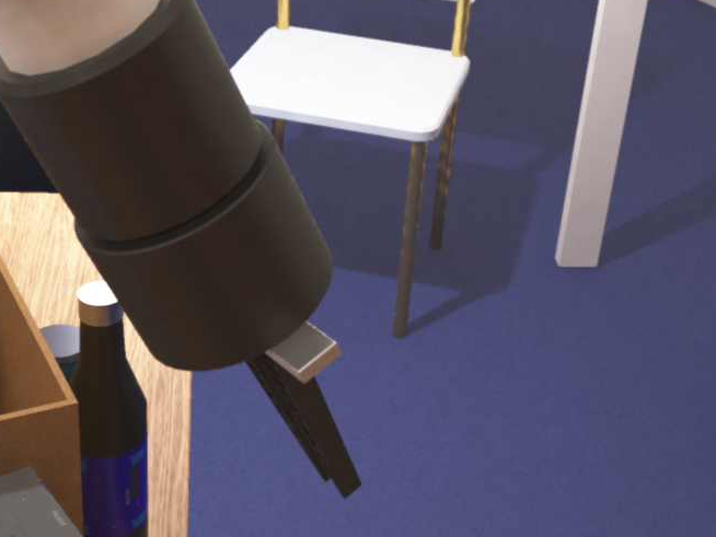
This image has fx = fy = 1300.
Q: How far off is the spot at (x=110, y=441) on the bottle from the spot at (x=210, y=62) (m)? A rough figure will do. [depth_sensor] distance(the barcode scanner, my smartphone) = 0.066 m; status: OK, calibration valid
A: 0.53
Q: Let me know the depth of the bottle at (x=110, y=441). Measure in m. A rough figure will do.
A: 0.89
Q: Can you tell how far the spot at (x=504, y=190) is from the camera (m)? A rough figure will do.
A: 3.19
